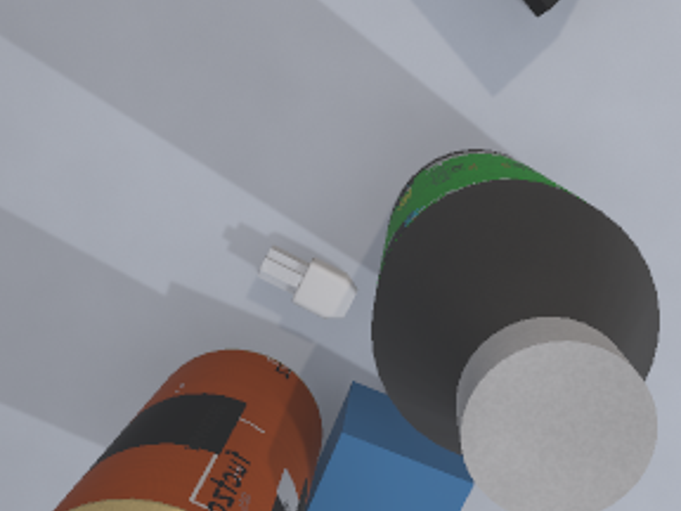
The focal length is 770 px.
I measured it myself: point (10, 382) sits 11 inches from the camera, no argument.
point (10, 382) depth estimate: 11 inches
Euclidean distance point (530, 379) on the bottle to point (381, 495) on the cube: 5.5 inches
